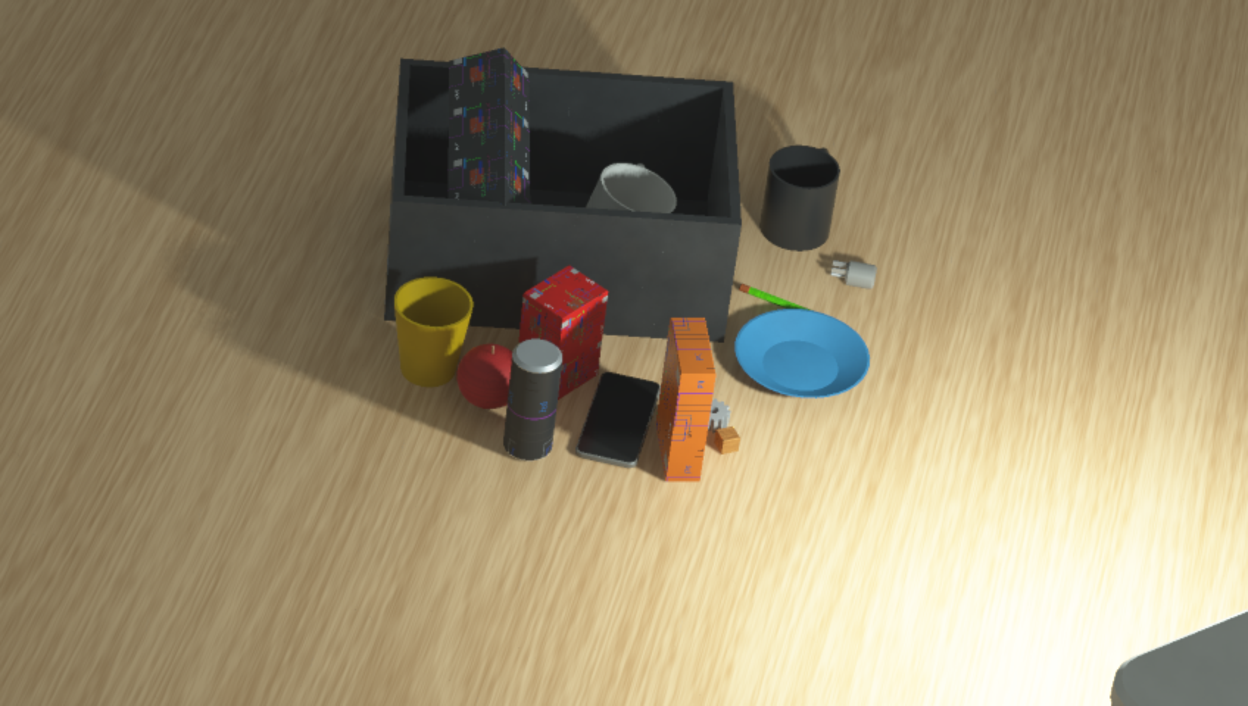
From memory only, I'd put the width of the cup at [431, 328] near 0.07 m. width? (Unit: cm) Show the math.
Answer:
Depth ≈ 402.2 cm
Edges: (398, 331), (465, 331)
Size in the image = 465 - 398 = 67 px
Focal length ≈ 3740 px
Actual size = depth * size in the image / focal length = 402.2 * 67 / 3740 = 7.2 cm
